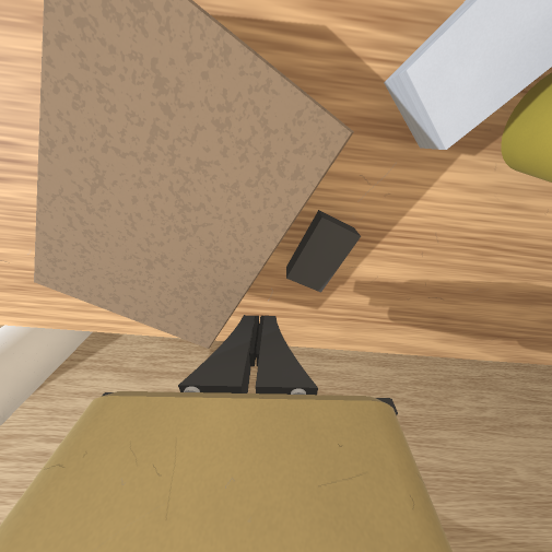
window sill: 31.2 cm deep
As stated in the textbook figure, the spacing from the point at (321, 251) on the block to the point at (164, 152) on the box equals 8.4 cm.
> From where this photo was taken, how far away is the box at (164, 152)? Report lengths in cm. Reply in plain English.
Seen from the camera, the box at (164, 152) lies at a depth of 6.5 cm.
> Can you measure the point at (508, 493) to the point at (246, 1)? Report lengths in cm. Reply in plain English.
As the crow flies, the point at (508, 493) to the point at (246, 1) is 59.7 cm.
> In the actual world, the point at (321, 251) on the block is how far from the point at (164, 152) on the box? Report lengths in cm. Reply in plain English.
In the real scene, the point at (321, 251) on the block and the point at (164, 152) on the box are separated by 8.4 cm, point to point.
